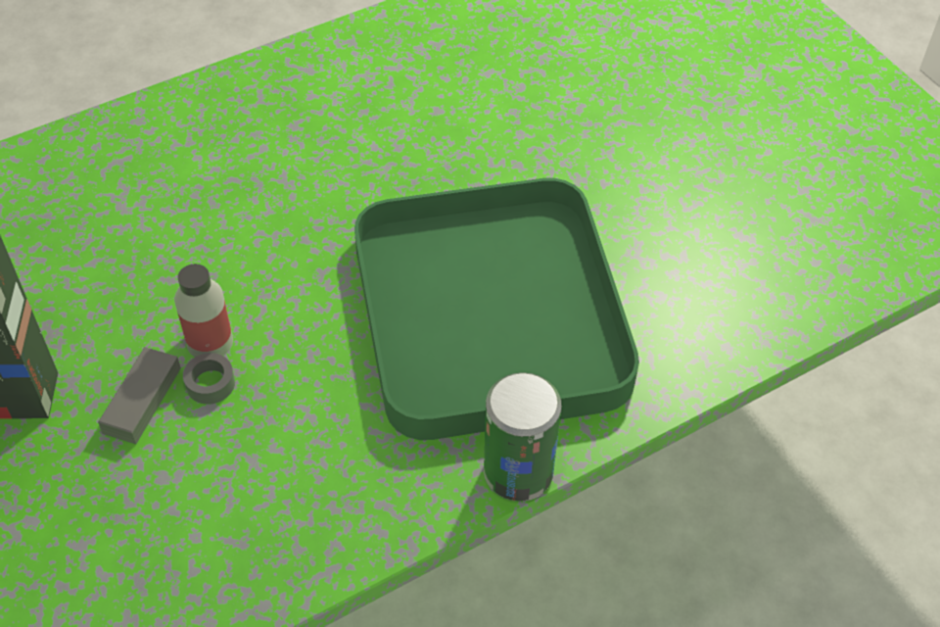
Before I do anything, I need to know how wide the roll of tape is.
Somewhere near 4.7 centimetres.
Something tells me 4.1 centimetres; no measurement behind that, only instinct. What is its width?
I'd estimate 4.7 centimetres.
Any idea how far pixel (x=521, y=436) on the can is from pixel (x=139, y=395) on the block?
roughly 38.8 centimetres
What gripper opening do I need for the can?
Somewhere near 6.5 centimetres.
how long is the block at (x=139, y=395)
Roughly 9.7 centimetres at its longest.
